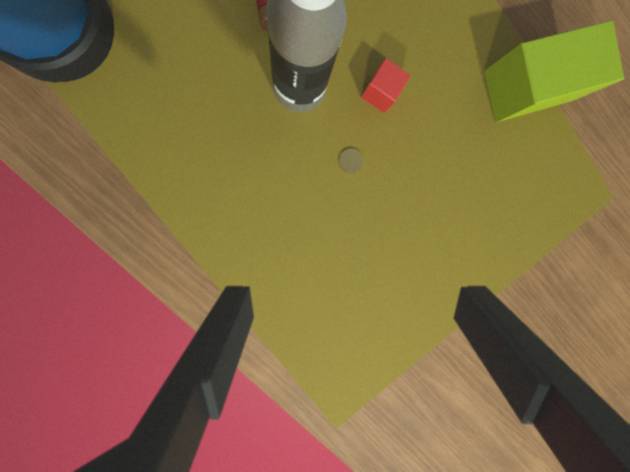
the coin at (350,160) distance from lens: 239 mm
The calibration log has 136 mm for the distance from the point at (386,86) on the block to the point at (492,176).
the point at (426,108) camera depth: 247 mm
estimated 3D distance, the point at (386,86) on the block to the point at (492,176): 136 mm
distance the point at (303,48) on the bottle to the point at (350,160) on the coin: 104 mm
